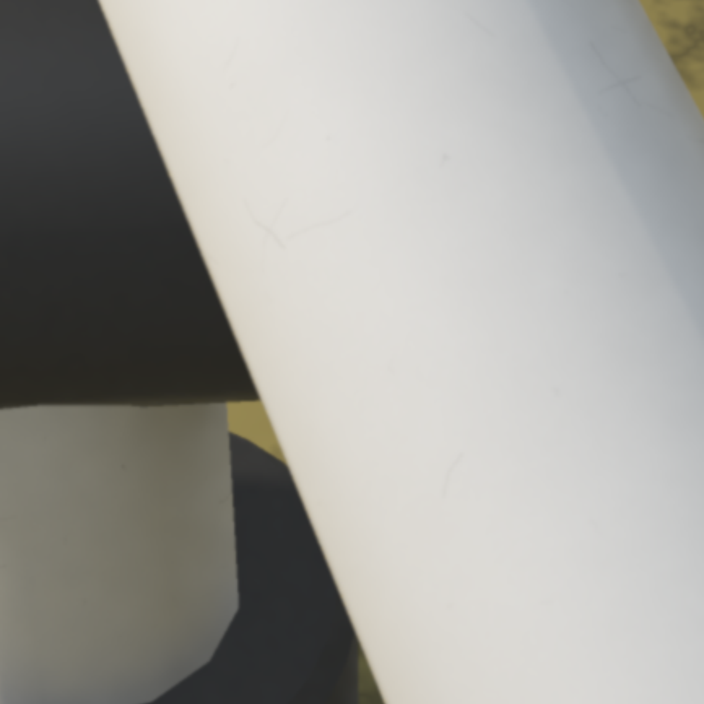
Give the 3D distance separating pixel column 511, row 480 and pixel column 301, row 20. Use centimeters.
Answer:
7 cm.
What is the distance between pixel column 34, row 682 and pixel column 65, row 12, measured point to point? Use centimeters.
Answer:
13.8 cm.
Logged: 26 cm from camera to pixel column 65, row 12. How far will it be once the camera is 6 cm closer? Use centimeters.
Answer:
20 cm.
